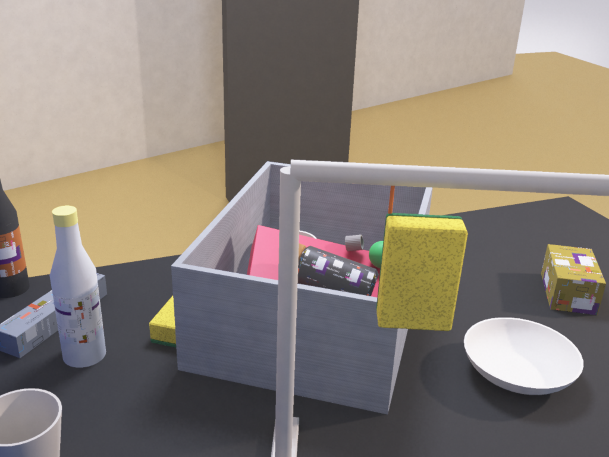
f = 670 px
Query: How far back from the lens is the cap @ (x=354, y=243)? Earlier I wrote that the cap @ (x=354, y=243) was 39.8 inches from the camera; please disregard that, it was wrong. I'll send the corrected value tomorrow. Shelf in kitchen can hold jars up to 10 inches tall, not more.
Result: The camera is separated from the cap @ (x=354, y=243) by 40.9 inches.
